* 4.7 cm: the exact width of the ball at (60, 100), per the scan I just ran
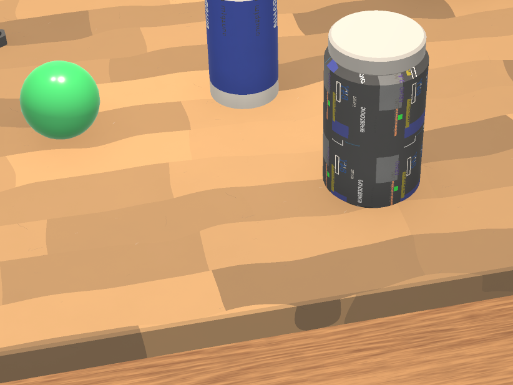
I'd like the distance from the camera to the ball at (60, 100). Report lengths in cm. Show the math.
Physical span = 4.7 cm (from the question)
Edges: (24, 117), (95, 82)
Apparent span = √((95 - 24)² + (117 - 82)²) = 79 px
Focal length ≈ 1160 px
Distance from the camera = focal length × physical span / apparent span = 1160 × 4.7 / 79 = 69.0 cm
